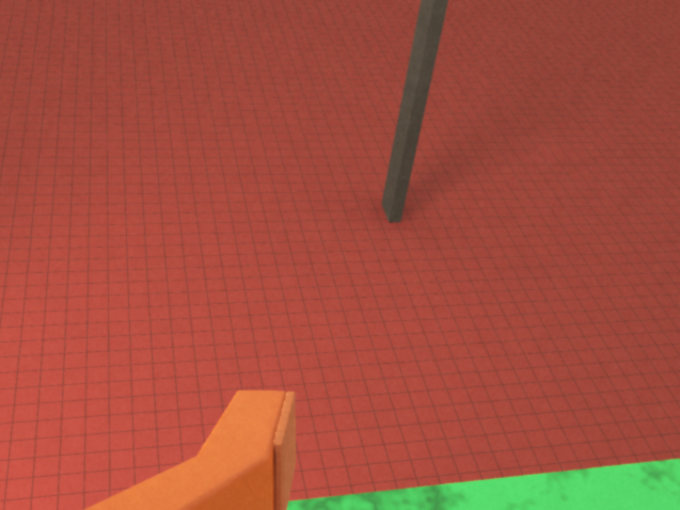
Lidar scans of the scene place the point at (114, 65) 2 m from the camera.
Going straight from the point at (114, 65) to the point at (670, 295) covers 1.31 m.
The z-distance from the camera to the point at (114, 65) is 2 m.
